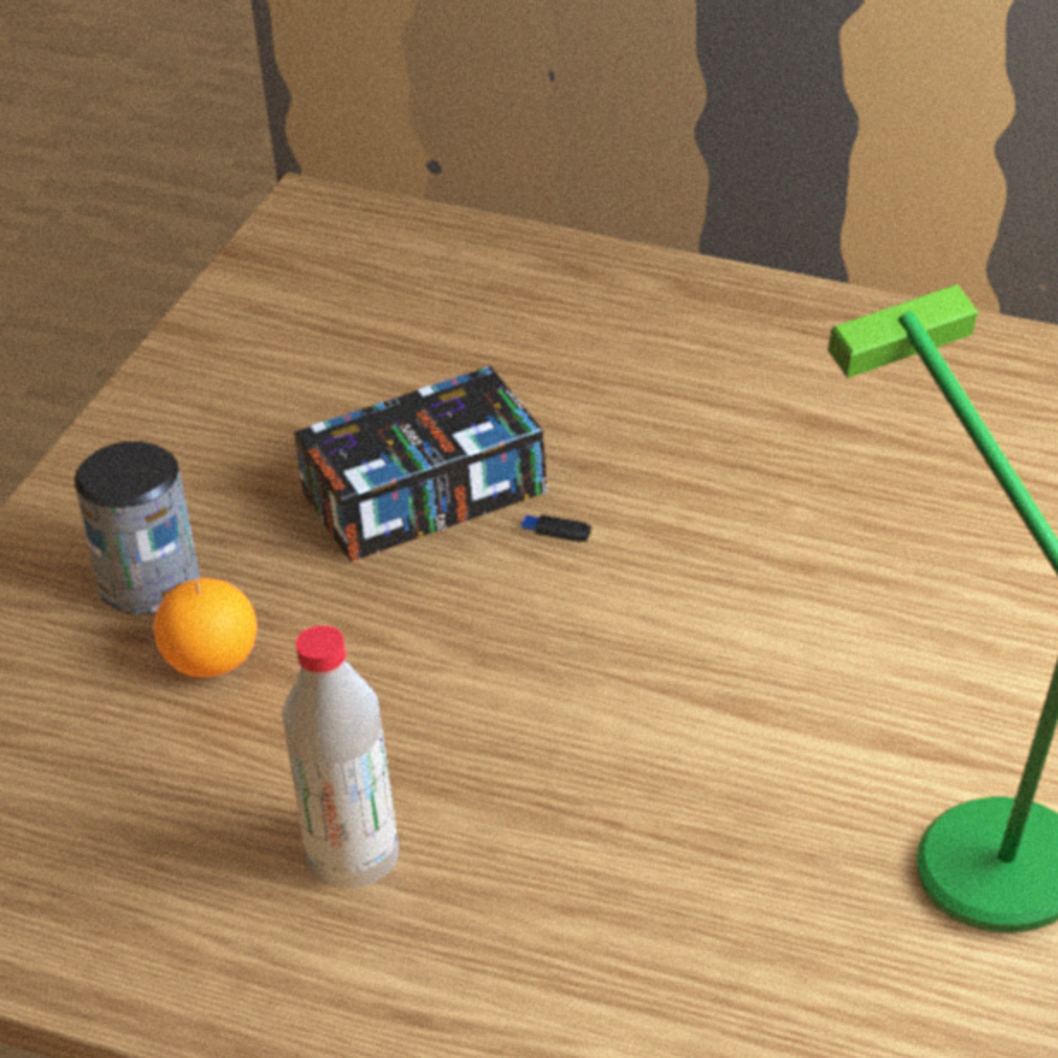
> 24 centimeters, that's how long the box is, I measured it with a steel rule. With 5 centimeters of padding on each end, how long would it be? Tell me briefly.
That comes to 34 centimeters.
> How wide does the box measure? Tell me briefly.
For the box, the width is 14 centimeters.
